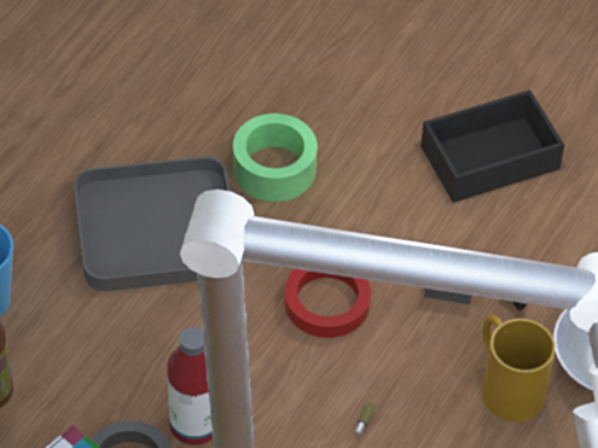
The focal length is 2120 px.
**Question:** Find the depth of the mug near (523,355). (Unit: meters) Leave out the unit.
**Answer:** 2.54

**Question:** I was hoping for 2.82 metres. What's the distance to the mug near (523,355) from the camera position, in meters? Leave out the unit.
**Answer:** 2.54

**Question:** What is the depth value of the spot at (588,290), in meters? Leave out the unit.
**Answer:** 1.98

